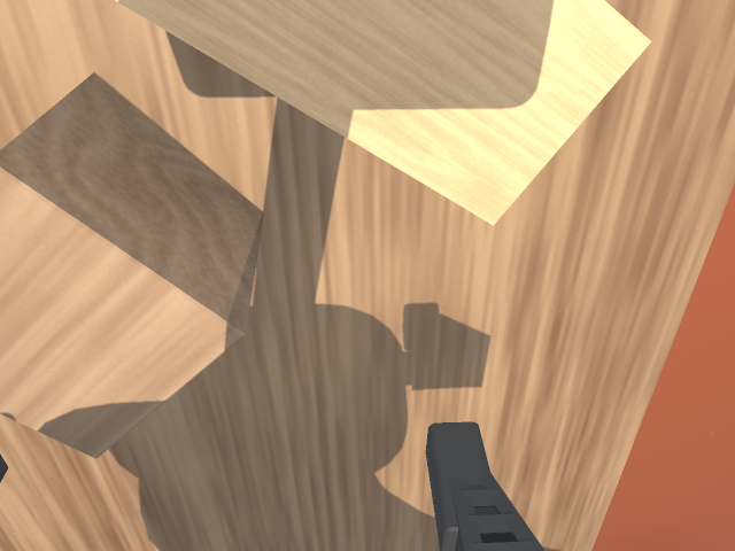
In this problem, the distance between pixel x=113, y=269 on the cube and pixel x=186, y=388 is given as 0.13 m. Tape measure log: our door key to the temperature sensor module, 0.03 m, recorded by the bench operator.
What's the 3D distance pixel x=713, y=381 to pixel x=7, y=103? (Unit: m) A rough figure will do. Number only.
0.32
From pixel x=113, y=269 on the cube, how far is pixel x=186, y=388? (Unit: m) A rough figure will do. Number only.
0.13
